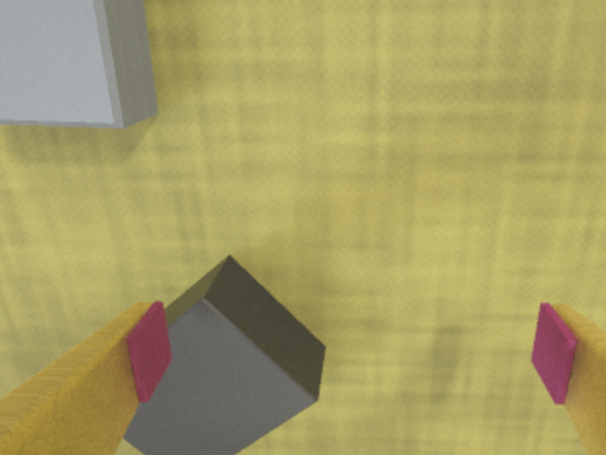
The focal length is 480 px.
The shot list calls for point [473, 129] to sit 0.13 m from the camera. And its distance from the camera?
Somewhere near 0.114 m.
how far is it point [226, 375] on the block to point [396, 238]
Approximately 0.056 m.
